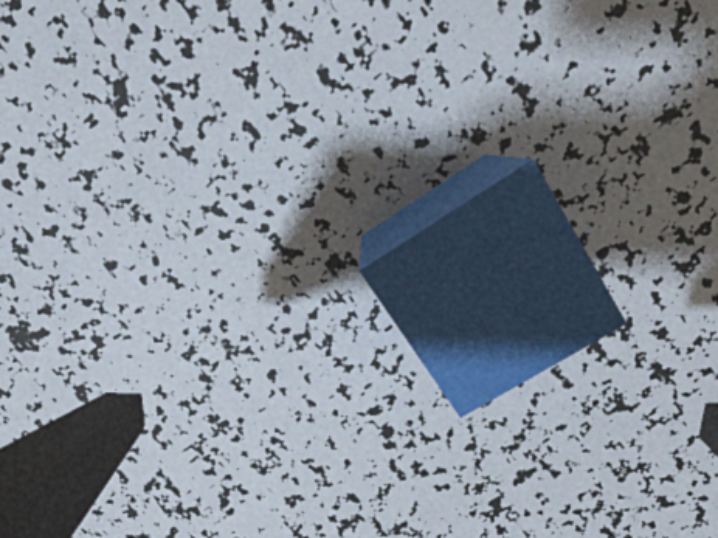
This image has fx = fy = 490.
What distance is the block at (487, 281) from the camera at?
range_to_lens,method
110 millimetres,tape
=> 110 millimetres
